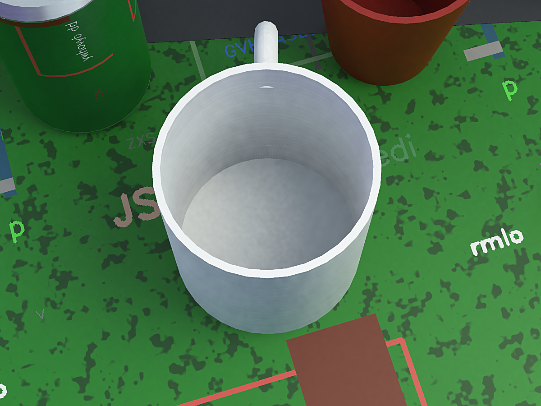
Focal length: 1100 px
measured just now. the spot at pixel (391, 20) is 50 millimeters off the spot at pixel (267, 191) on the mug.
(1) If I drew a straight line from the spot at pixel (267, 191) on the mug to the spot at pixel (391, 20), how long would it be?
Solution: 50 millimeters
